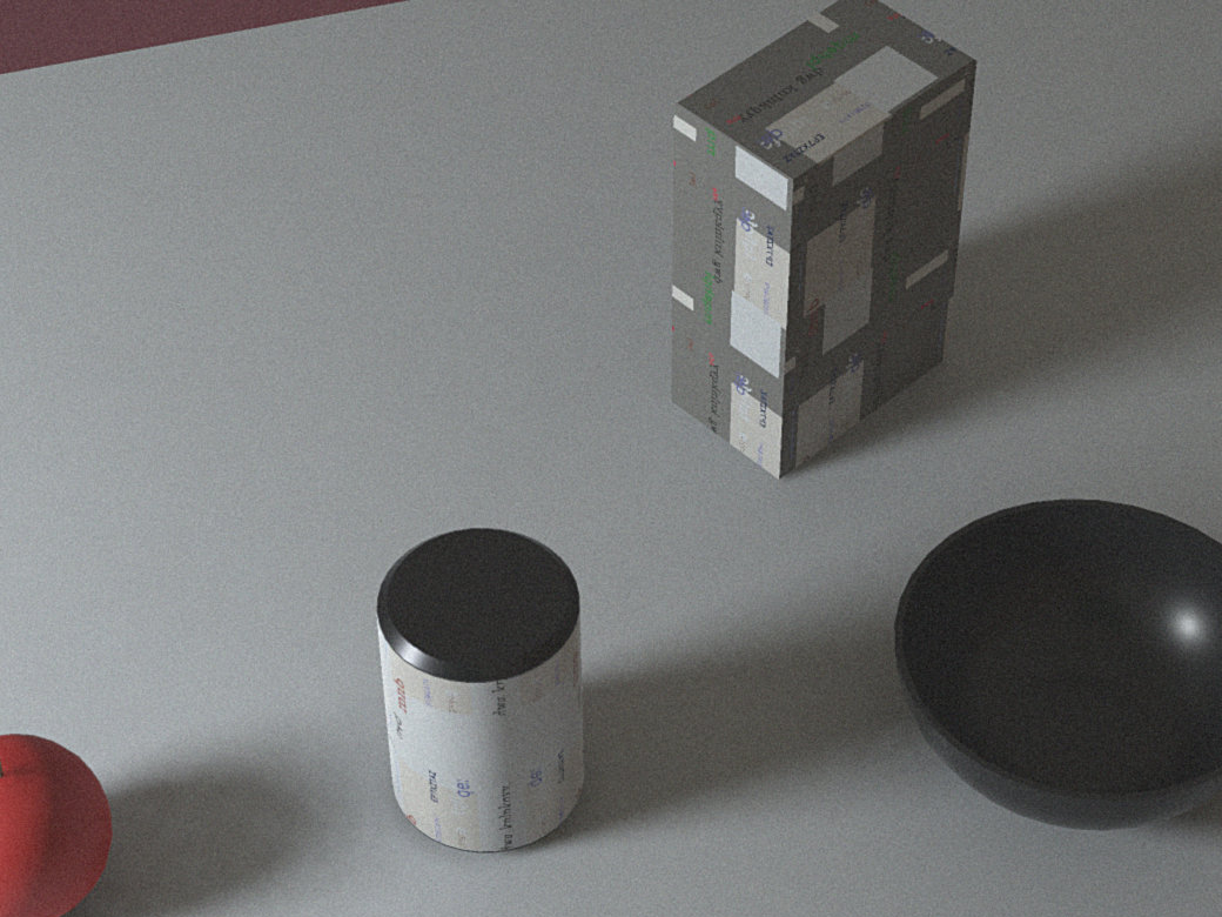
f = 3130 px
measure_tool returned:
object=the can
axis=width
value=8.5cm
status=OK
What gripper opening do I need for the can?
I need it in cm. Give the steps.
True size ~ 8.5 cm (your figure)
There's nothing to calculate: the width is 8.5 cm.
